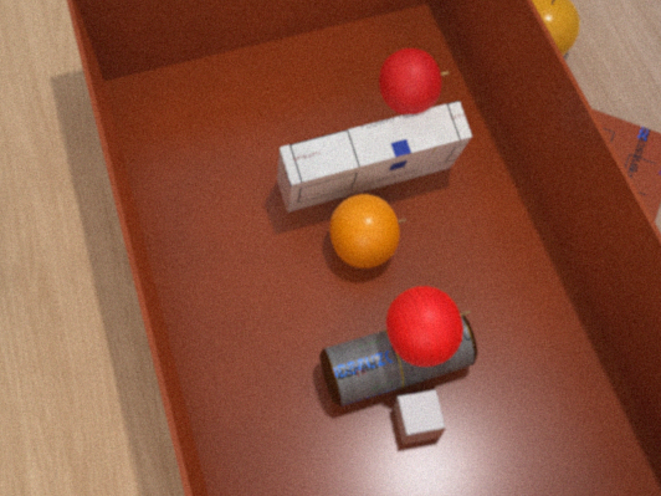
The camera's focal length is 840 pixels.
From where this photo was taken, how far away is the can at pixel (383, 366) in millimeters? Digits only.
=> 725
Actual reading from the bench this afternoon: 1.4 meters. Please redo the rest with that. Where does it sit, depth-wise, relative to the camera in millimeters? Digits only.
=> 1400
